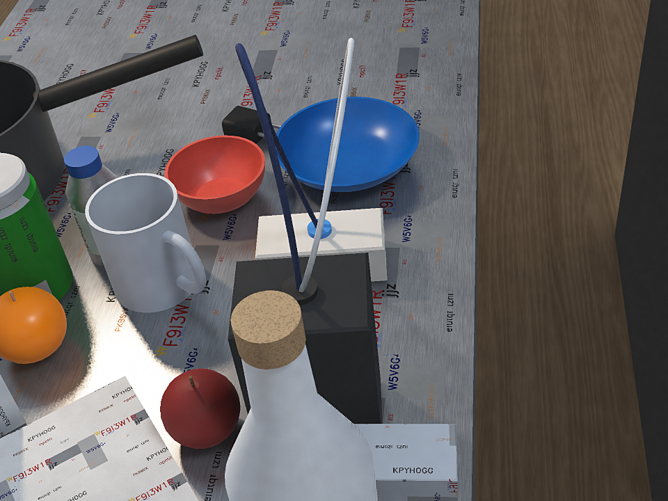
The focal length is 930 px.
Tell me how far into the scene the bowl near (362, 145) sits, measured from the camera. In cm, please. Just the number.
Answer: 96
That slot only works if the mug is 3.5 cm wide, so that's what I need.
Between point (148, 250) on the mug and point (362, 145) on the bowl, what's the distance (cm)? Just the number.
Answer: 28.4
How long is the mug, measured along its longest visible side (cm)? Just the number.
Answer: 12.2
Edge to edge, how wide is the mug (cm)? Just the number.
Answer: 7.6
